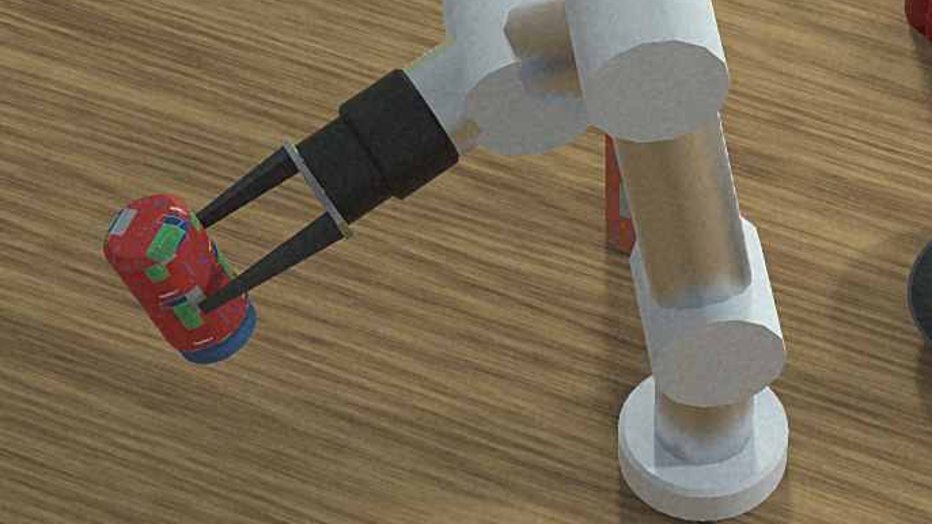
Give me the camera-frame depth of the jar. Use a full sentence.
Seen from the camera, the jar lies at a depth of 2.3 m.

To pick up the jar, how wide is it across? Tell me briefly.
Width-wise, the jar comes in at 0.06 m.

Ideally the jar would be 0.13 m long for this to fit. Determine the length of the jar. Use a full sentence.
The span of the jar along its longest direction is 0.12 m.

